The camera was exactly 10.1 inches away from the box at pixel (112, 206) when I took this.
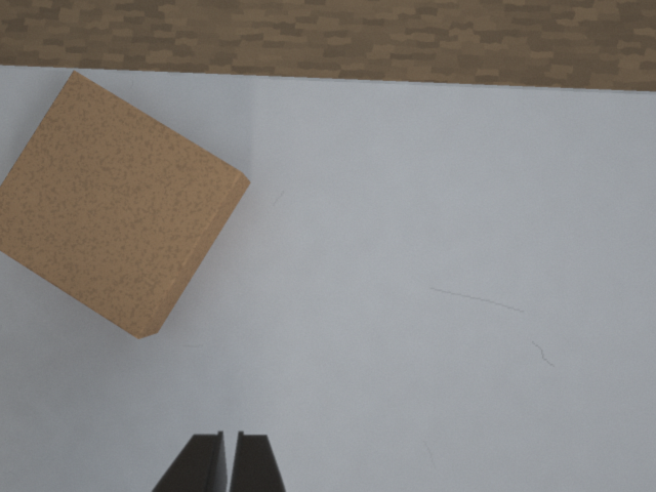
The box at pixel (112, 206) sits 10.1 inches from the camera.
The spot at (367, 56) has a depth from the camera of 44.8 inches.
